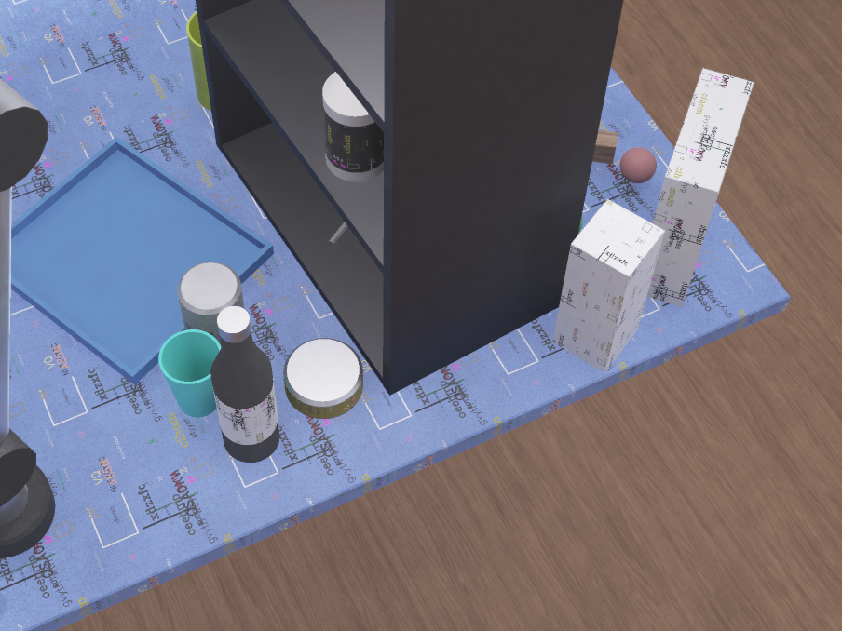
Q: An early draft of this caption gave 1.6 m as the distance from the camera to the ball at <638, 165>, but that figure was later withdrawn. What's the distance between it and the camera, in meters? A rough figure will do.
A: 1.7
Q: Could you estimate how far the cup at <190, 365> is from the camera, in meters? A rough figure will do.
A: 1.5
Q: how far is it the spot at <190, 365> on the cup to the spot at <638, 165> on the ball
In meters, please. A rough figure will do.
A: 0.6
